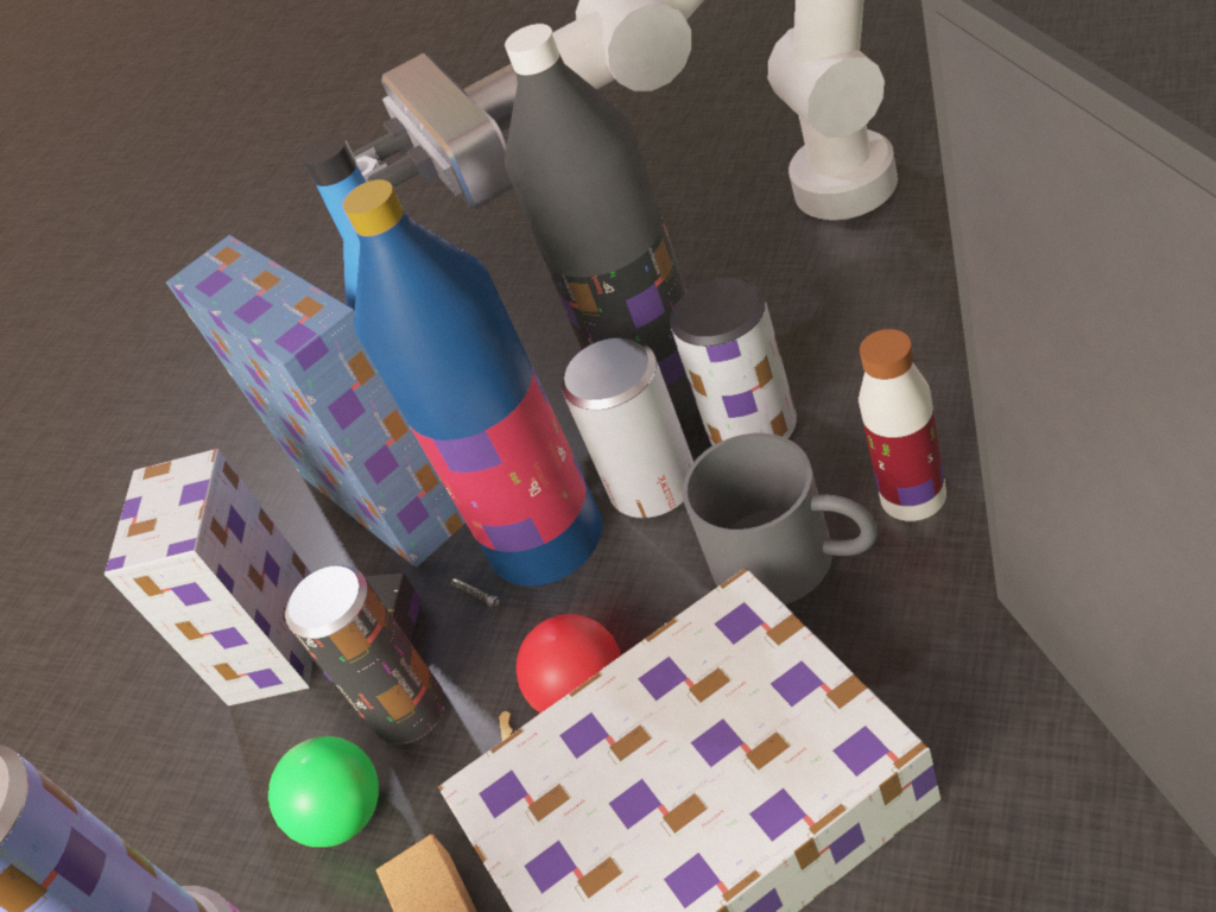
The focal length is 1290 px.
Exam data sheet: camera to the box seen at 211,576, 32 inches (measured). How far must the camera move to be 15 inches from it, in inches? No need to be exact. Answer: 17 inches
